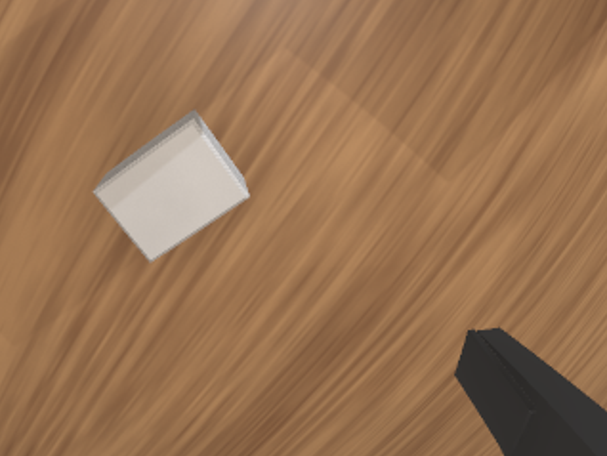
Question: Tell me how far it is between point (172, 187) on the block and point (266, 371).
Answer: About 0.125 m apart.

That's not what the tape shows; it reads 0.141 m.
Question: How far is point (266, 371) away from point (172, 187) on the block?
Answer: I get 0.141 m.

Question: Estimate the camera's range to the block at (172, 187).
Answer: 0.197 m.

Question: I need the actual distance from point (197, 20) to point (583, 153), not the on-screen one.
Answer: 0.247 m

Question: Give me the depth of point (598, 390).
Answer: The camera is 0.373 m from point (598, 390).

